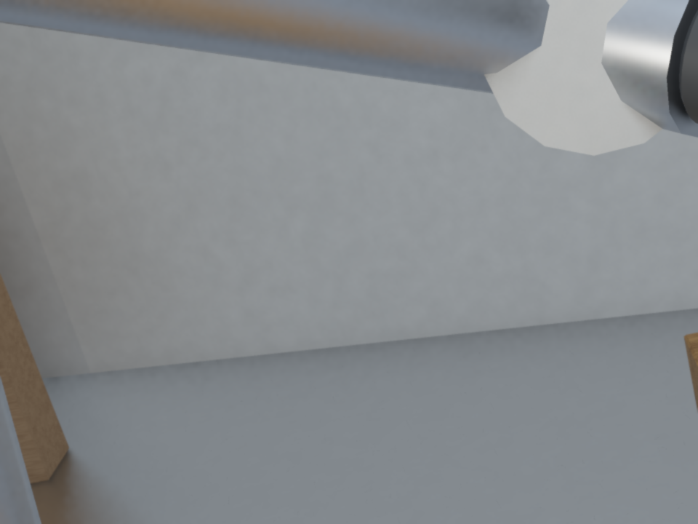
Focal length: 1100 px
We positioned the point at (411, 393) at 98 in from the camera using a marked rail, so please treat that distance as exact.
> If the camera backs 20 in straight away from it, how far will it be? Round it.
It works out to 118 in.
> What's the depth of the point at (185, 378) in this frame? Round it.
It's 115 in away.
